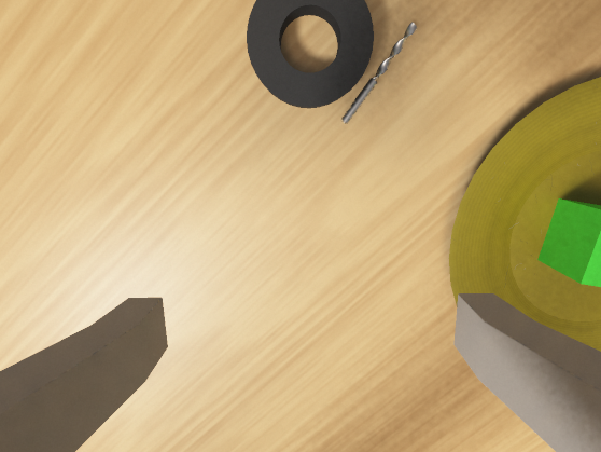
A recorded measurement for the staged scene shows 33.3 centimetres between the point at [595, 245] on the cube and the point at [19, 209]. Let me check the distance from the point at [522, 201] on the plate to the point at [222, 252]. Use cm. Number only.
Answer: 18.8
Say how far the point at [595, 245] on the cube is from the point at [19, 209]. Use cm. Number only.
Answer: 33.3
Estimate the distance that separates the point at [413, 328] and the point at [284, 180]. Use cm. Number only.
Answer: 13.2
